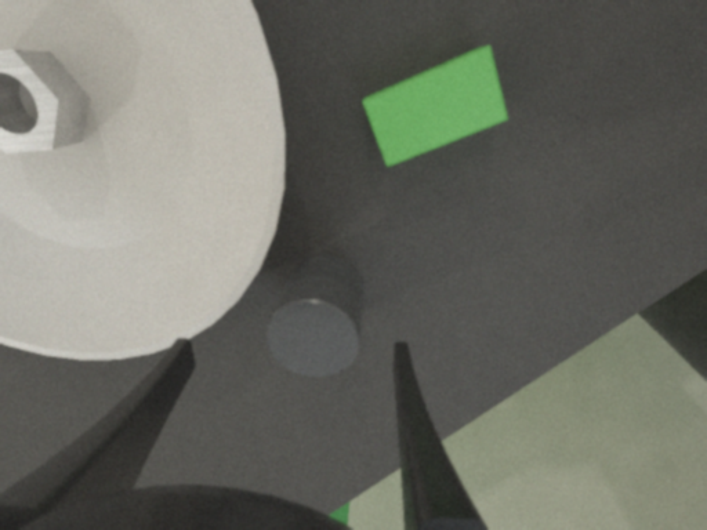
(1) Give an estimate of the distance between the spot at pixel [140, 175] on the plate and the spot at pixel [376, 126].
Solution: 8 centimeters.
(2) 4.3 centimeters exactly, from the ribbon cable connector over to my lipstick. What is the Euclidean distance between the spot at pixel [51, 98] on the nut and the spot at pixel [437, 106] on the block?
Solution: 10.5 centimeters.
